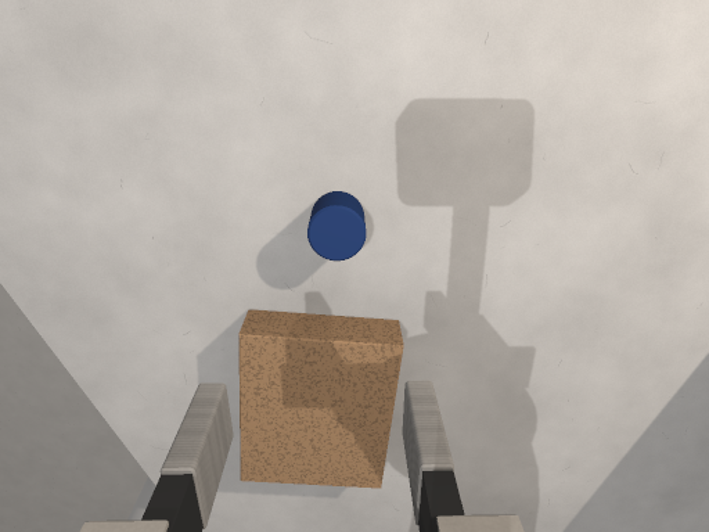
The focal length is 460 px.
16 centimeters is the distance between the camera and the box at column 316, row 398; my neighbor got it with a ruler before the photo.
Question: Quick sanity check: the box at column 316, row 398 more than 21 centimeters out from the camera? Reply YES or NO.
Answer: NO.

